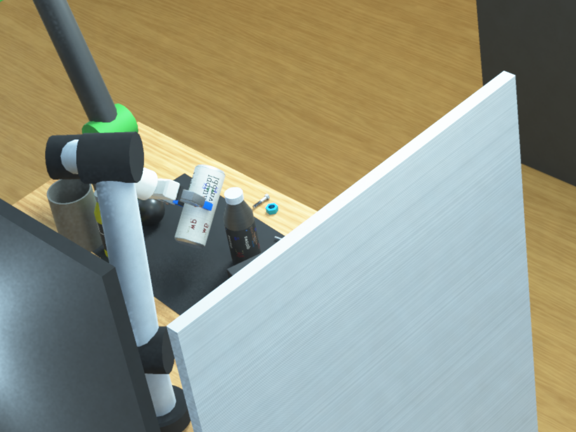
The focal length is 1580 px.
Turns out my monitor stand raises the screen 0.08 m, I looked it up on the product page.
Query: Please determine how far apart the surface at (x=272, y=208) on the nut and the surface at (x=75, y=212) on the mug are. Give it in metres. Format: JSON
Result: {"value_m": 0.35}
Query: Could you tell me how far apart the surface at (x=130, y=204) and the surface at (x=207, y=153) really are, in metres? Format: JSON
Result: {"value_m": 2.23}
